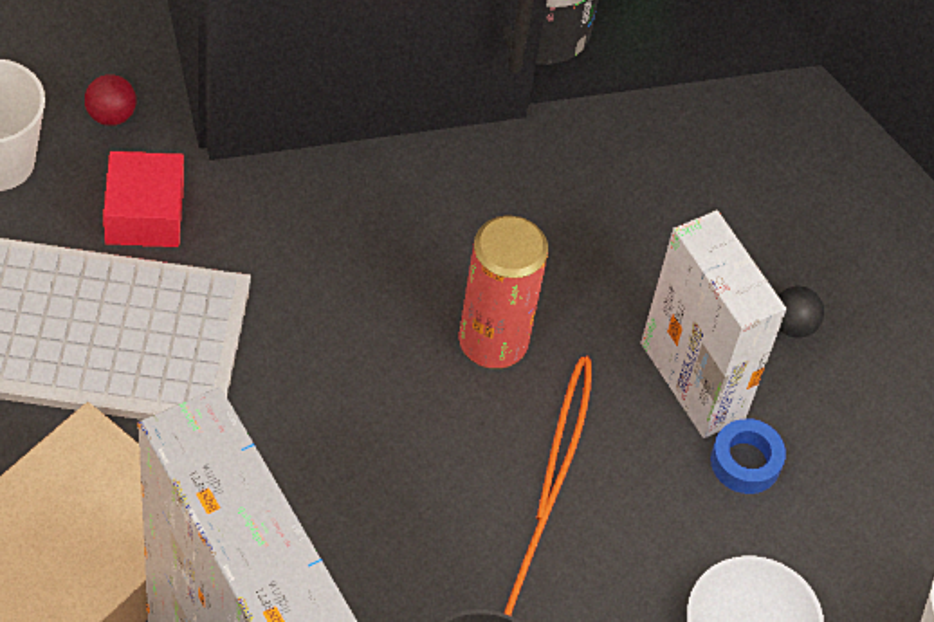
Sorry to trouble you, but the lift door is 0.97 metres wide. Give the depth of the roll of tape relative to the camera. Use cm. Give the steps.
Physical size ~ 5.3 cm
Edges: (714, 445), (782, 467)
Size in pixels = sqrt((782 - 714)**2 + (467 - 445)**2) = 71 px
Focal length ~ 2360 px
Distance from the camera = focal length * physical size / size in pixels = 2360 * 5.3 / 71 = 176.2 cm
